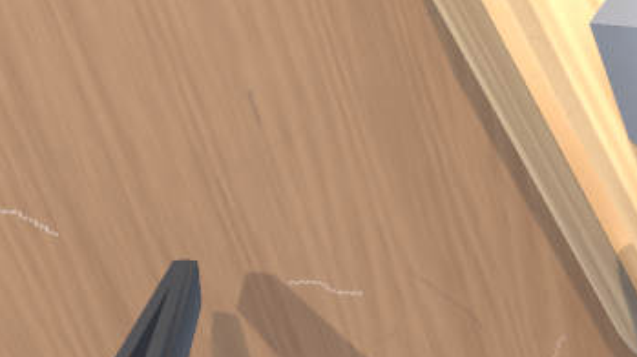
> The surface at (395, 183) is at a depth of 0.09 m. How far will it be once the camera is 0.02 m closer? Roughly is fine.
0.07 m
